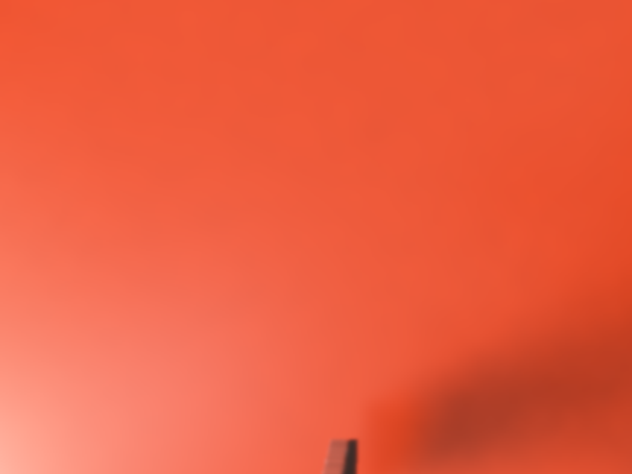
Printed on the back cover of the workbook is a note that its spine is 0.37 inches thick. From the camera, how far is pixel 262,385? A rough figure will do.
That's 6 inches.
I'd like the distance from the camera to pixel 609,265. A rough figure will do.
It's 5 inches away.
